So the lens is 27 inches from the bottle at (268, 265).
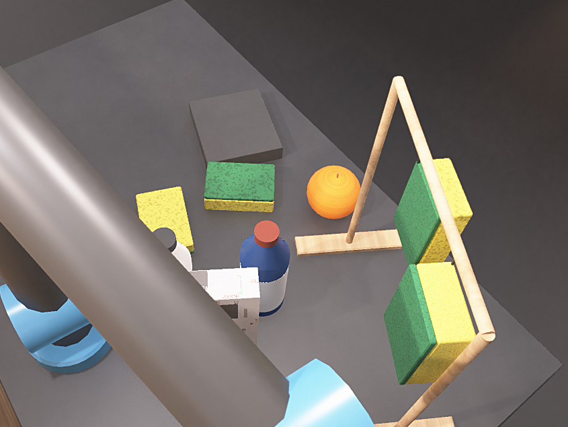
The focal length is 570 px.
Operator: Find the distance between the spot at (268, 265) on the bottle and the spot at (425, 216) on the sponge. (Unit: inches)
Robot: Between the spot at (268, 265) on the bottle and the spot at (425, 216) on the sponge, the distance is 8.6 inches.
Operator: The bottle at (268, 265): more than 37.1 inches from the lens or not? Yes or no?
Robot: no
